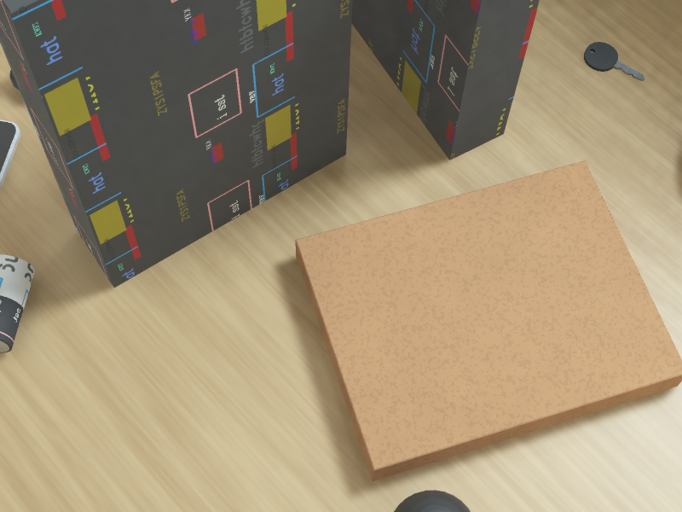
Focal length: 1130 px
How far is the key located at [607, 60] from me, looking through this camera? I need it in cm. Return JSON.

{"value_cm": 90.7}

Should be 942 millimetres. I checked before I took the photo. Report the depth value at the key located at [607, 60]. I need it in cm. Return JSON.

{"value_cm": 94.2}

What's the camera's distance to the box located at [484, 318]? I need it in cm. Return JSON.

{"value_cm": 80.6}

